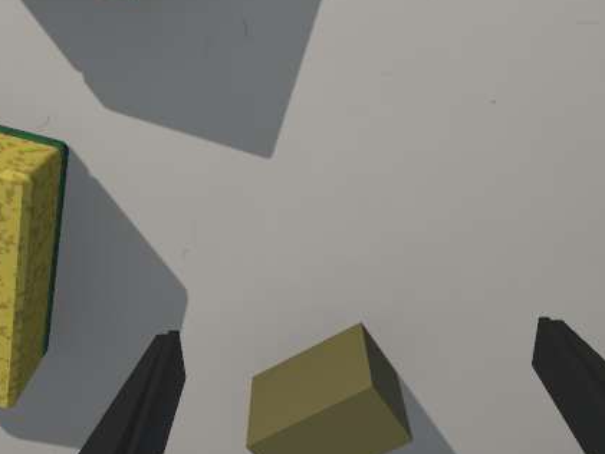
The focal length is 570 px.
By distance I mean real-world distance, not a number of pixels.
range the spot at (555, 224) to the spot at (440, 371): 0.082 metres
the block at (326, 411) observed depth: 0.21 metres
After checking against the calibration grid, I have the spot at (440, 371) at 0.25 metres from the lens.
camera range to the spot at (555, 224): 0.219 metres
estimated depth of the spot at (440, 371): 0.25 metres
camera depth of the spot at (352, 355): 0.223 metres
